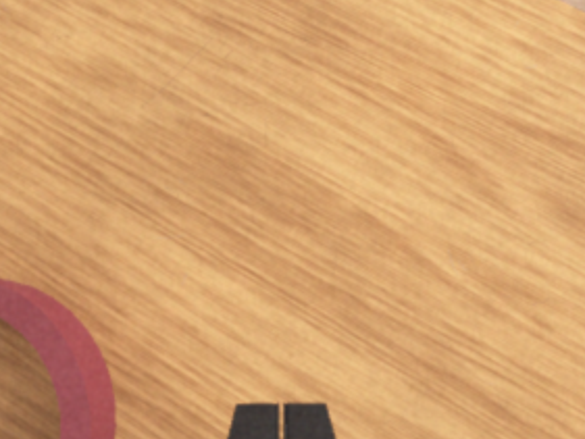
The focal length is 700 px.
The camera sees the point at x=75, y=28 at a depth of 24.3 centimeters.
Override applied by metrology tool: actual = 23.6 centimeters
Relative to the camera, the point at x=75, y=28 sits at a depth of 23.6 centimeters.
